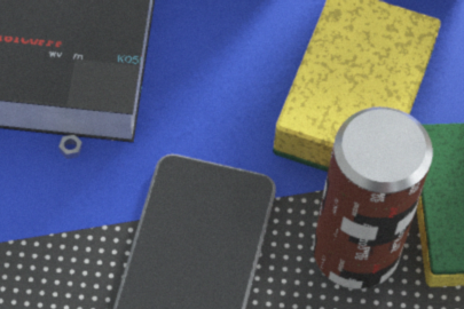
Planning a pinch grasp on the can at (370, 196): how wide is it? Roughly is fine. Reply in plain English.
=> Maybe 5 cm.
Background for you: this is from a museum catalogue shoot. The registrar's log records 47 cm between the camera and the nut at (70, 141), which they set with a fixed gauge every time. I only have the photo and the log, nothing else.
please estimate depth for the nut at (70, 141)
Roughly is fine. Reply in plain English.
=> You said it's 47 cm.
